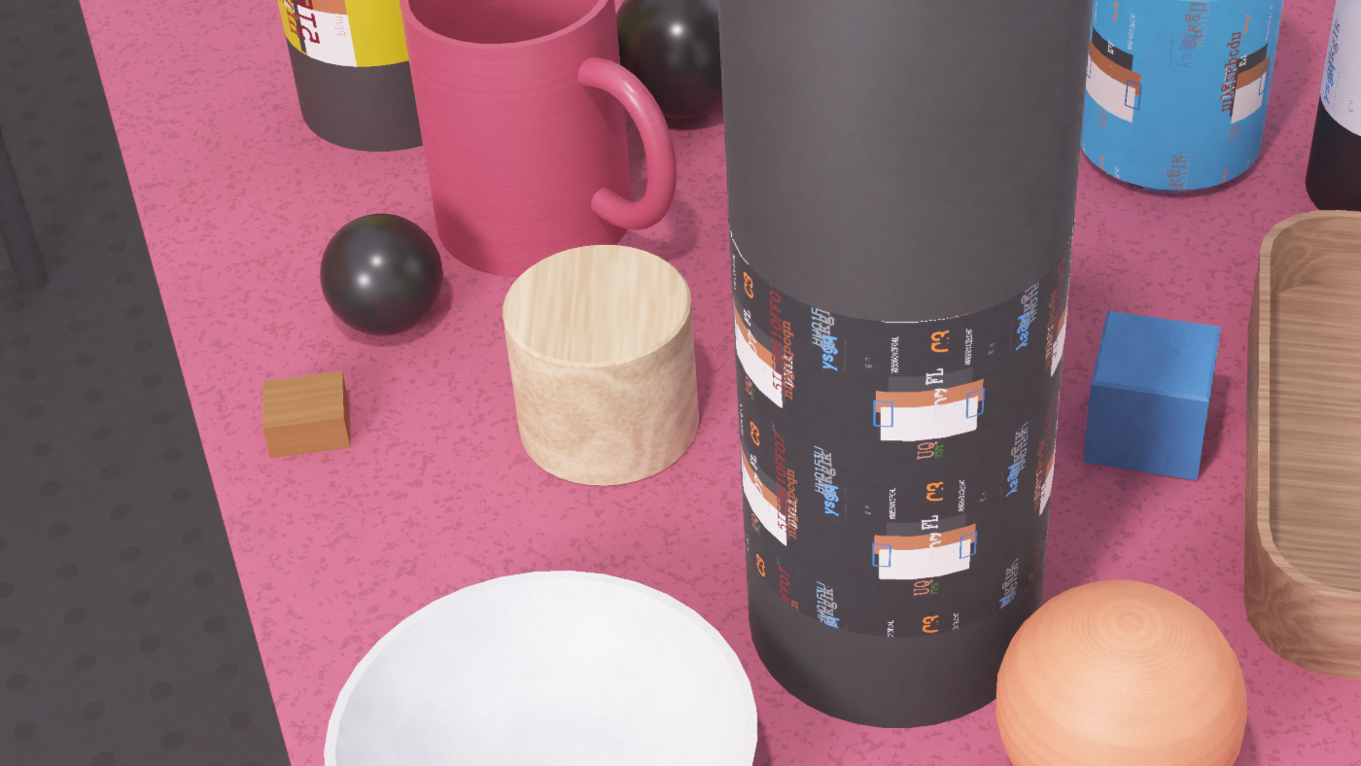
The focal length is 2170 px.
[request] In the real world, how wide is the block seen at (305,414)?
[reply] Something like 28 mm.
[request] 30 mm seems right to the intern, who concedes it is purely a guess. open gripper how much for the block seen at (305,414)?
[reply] I'd put it at 28 mm.
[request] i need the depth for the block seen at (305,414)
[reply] 721 mm or so.
